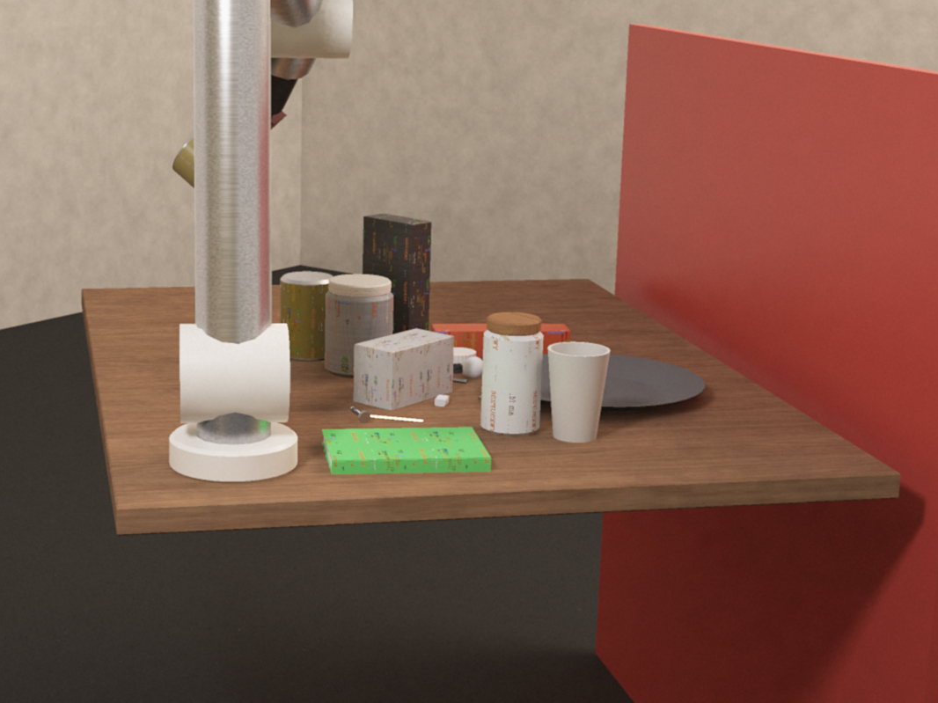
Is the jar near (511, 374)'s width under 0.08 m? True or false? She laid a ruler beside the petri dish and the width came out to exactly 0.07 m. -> True.
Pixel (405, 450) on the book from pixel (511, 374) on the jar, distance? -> 0.17 m.
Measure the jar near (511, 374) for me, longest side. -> 0.14 m.
